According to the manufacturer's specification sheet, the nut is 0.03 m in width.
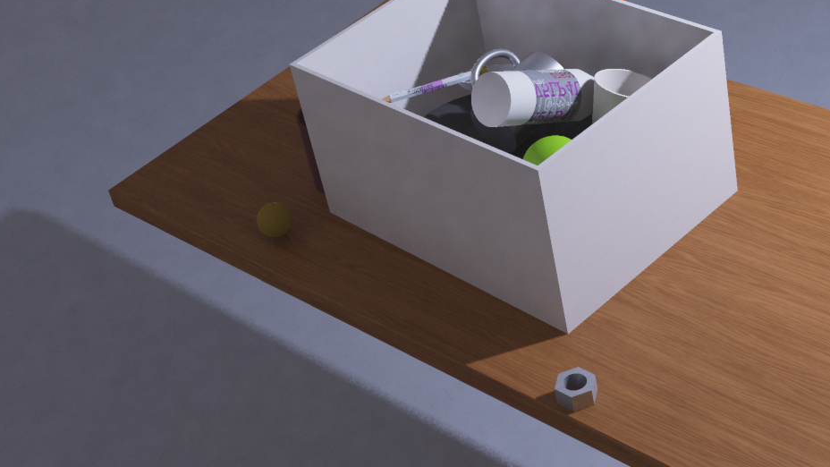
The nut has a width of 0.03 m.
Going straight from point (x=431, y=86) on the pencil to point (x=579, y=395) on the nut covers 0.35 m.
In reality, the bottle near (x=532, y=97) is 0.04 m wide.
